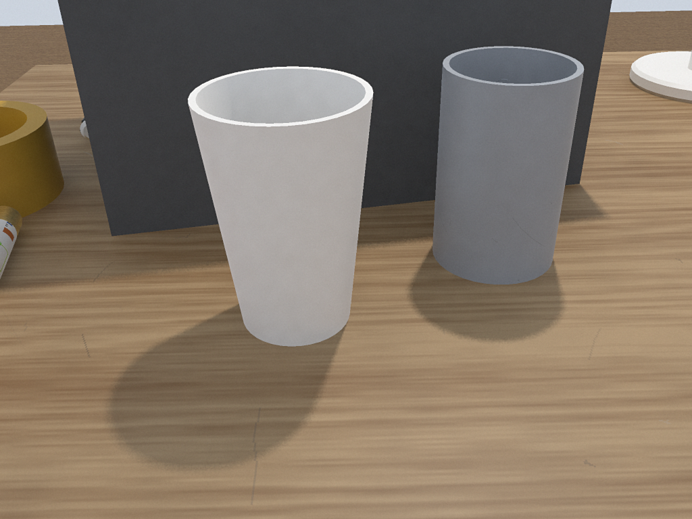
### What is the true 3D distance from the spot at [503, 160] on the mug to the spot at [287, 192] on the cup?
11 cm

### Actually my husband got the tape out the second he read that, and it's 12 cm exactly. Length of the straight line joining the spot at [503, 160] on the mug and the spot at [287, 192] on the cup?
12 cm

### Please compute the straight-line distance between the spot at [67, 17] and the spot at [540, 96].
25 cm

